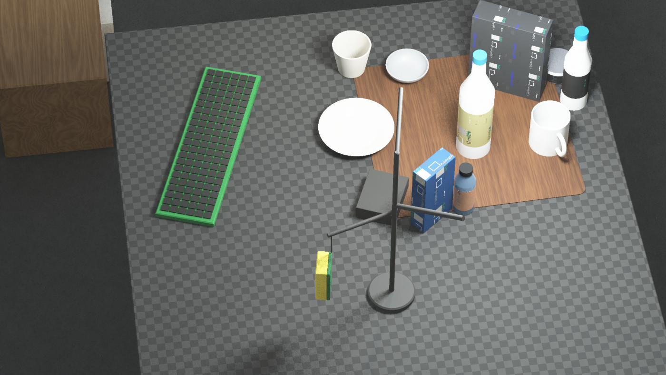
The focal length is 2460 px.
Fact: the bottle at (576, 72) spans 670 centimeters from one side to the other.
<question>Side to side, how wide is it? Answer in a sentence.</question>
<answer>That 670 centimeters doesn't fit this picture. I'd estimate 6 centimeters.</answer>
